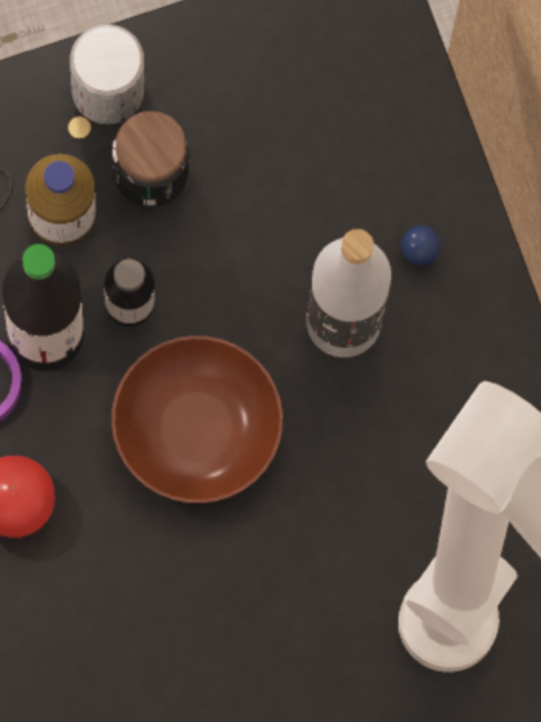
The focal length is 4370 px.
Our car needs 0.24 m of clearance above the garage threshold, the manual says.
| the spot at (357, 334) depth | 4.34 m |
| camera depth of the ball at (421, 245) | 4.42 m |
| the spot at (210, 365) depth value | 4.41 m |
